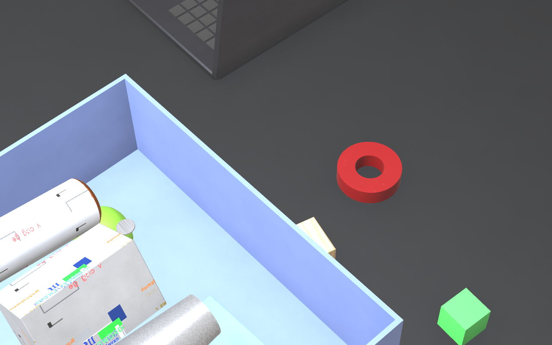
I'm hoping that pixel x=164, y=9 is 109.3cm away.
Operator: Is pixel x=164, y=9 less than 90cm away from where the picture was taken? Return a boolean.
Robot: false
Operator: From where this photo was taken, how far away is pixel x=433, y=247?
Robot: approx. 109cm
